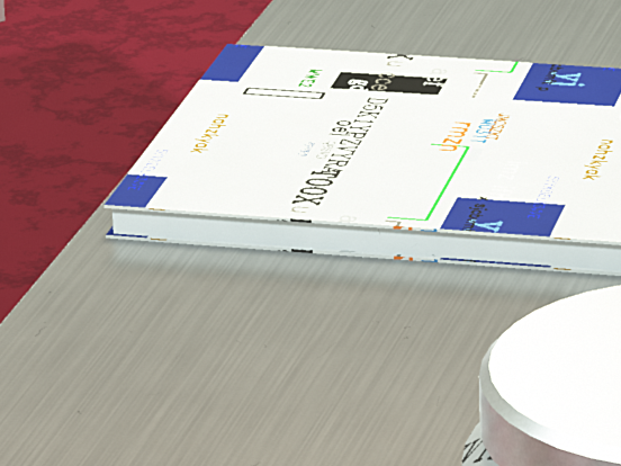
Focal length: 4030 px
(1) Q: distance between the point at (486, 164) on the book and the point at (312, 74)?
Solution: about 3.8 inches
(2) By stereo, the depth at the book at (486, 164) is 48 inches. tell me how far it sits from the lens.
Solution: 48 inches
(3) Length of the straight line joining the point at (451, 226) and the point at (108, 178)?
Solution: about 89 inches
